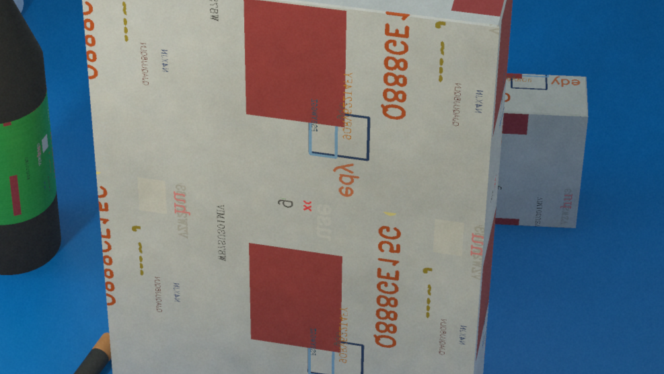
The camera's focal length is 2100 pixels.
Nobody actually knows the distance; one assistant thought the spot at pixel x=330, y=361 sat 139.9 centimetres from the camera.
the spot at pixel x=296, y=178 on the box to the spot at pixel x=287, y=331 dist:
10.5 centimetres
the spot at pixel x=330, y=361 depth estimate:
110.2 centimetres
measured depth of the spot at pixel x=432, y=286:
105.3 centimetres
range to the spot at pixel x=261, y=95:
99.6 centimetres
